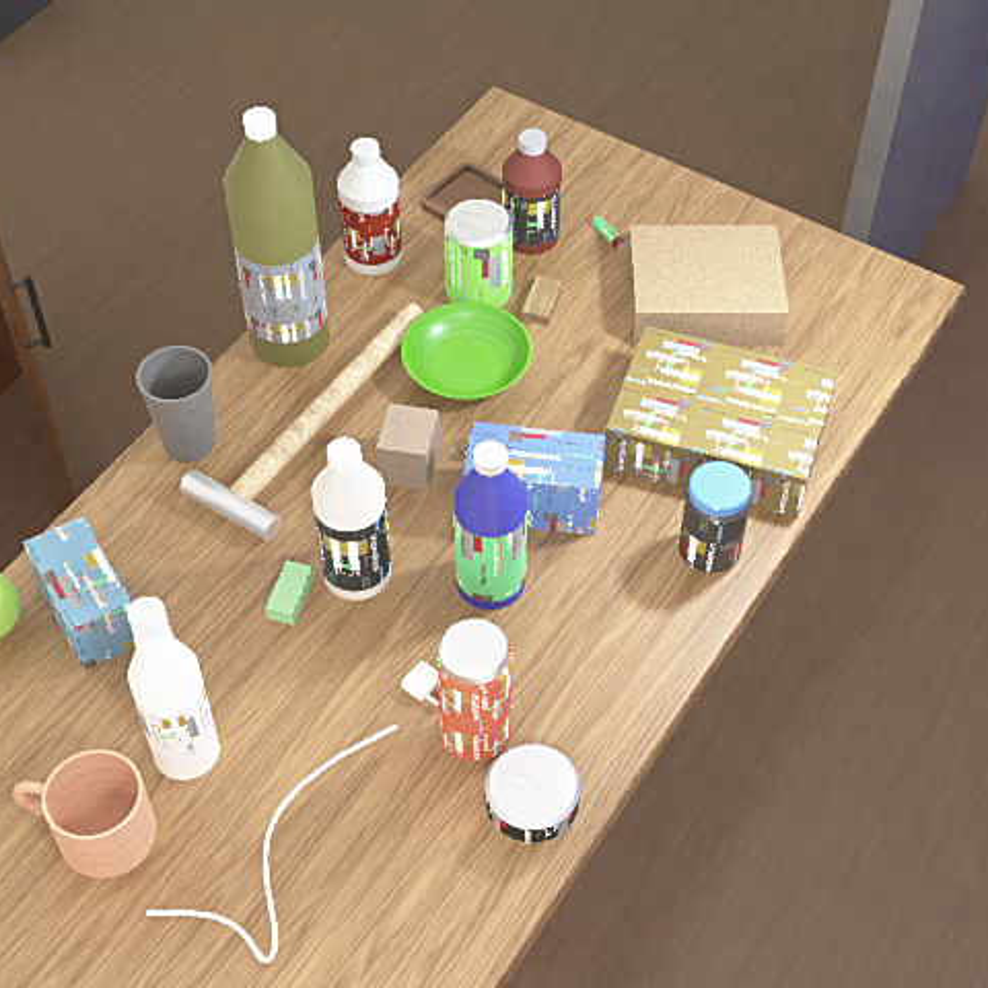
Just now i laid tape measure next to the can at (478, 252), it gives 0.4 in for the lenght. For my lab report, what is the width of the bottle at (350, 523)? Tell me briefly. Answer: Something like 0.2 feet.
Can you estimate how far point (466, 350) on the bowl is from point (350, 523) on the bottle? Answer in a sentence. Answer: It's about 1.2 feet.
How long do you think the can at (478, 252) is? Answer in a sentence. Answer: Roughly 0.4 feet. The 0.4 in figure must have the wrong number or unit.
